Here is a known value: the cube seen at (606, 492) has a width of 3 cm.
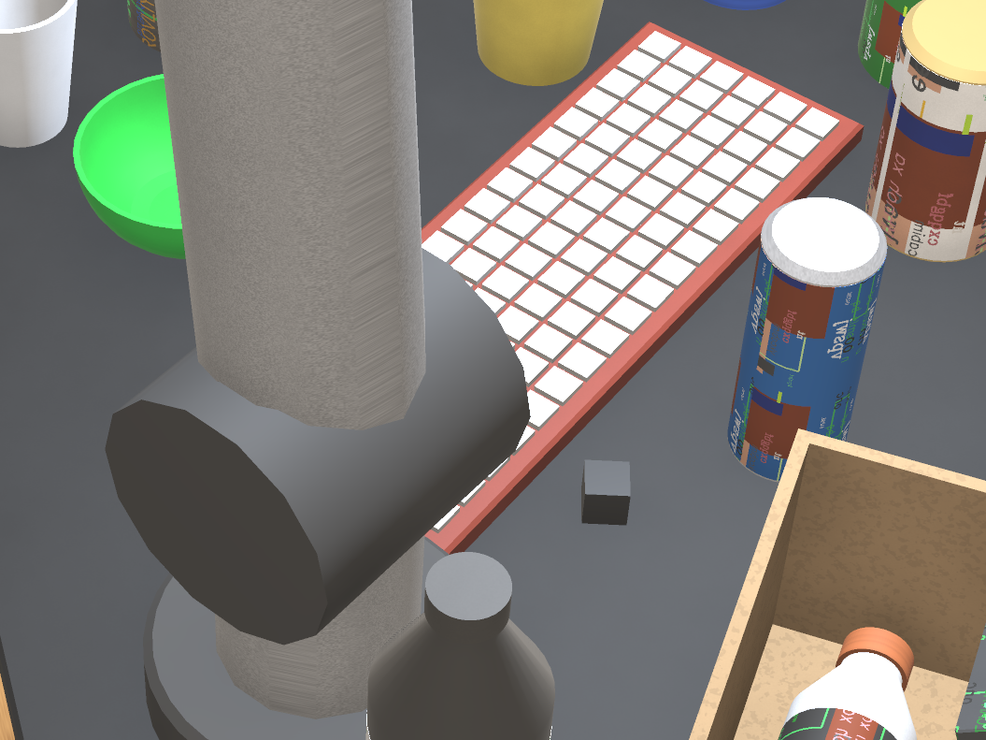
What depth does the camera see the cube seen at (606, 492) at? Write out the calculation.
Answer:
Actual size ≈ 3.0 cm (from the question)
Edges: (581, 491), (630, 493)
Size in pixels = √((630 − 581)² + (493 − 491)²) = 49 px
Focal length ≈ 2740 px
Distance = focal length × actual size ÷ size in pixels = 2740 × 3.0 ÷ 49 = 167.8 cm
